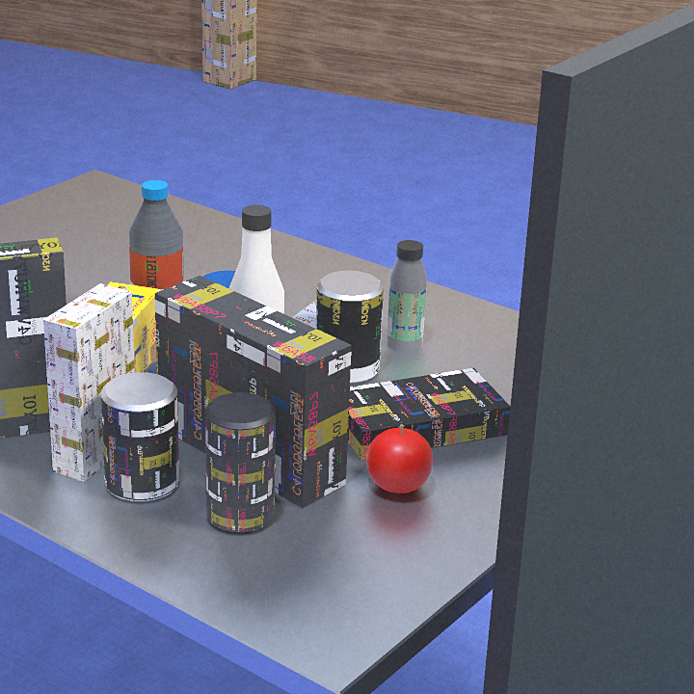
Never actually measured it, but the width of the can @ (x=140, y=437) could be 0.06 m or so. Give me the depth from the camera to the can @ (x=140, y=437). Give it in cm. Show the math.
Actual size ≈ 7.2 cm
Edge pixels: (103, 437), (177, 436)
Size in pixels = √((177 - 103)² + (437 - 436)²) = 74 px
Focal length ≈ 1540 px
Distance from the camera = focal length · actual size / size in pixels = 1540 · 7.2 / 74 = 149.8 cm
